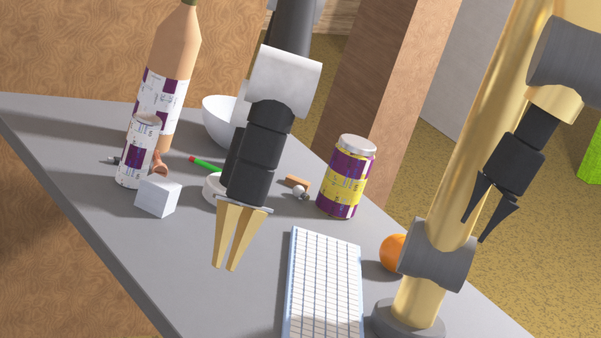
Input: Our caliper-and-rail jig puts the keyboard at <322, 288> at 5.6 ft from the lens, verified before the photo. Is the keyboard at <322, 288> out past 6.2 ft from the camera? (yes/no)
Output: No.
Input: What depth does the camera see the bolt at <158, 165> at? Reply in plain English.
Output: The bolt at <158, 165> has a depth from the camera of 6.2 ft.
